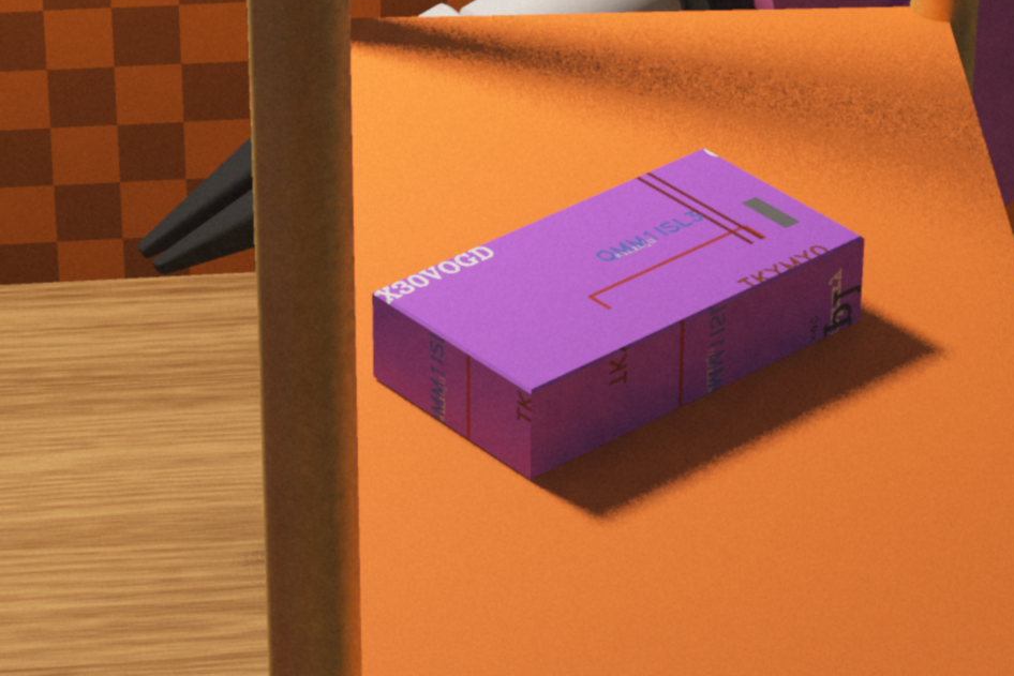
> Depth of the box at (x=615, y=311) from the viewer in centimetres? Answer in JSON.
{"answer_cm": 110.2}
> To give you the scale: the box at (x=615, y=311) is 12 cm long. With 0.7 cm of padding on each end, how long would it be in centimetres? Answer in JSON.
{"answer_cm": 13.4}
